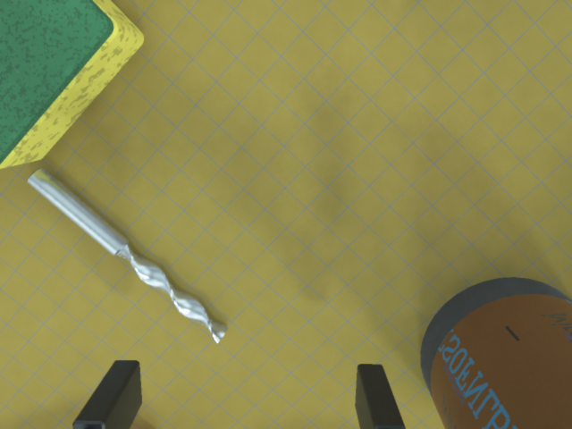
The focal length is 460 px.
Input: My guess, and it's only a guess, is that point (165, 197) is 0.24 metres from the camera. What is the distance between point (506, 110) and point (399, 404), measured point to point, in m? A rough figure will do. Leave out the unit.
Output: 0.12
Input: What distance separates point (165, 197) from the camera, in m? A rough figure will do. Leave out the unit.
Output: 0.16
